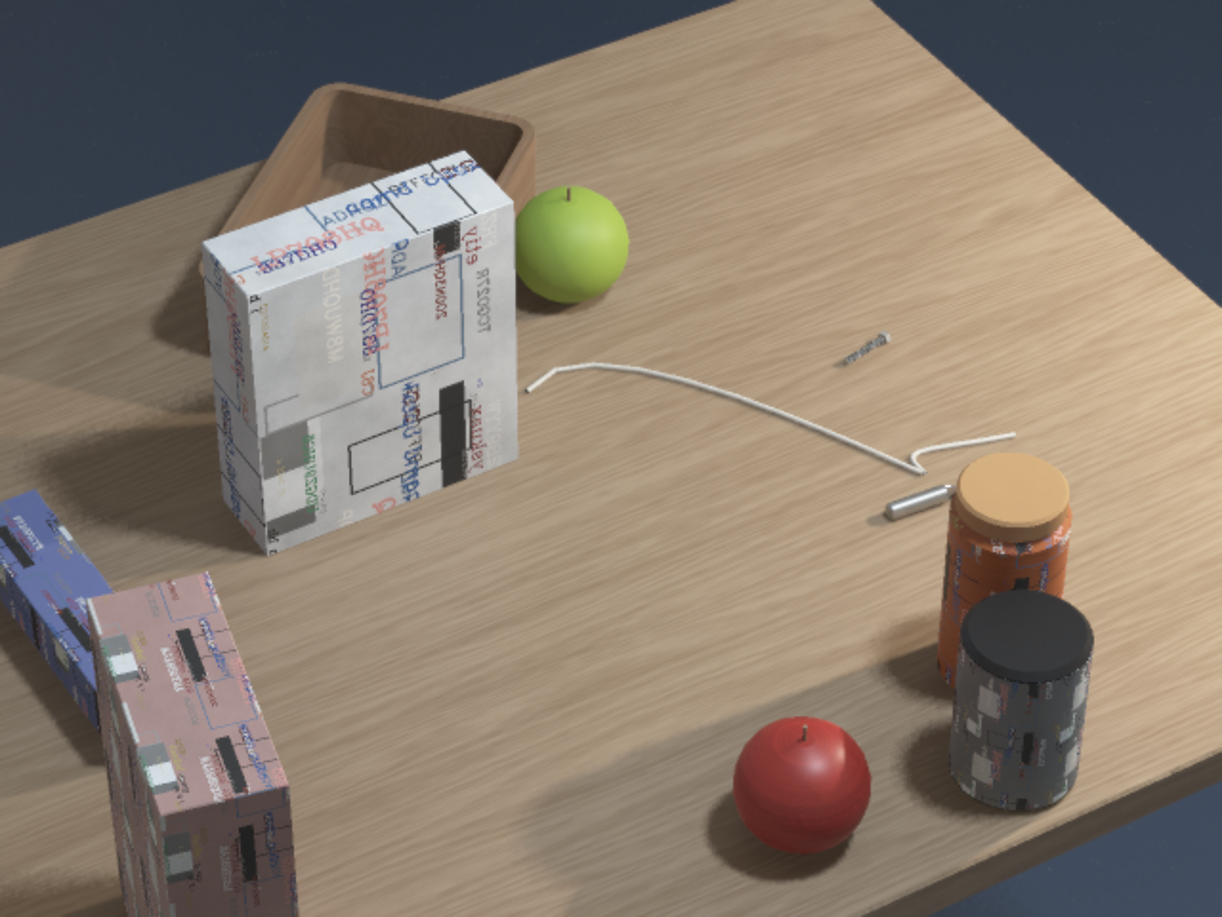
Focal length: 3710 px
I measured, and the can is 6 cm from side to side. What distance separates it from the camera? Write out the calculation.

Actual span ≈ 6.0 cm (your figure)
Edge pixels: (954, 692), (1085, 708)
Span in pixels = √((1085 - 954)² + (708 - 692)²) = 132 px
Depth = focal length × actual span / span in pixels = 3710 × 6.0 / 132 = 168.6 cm
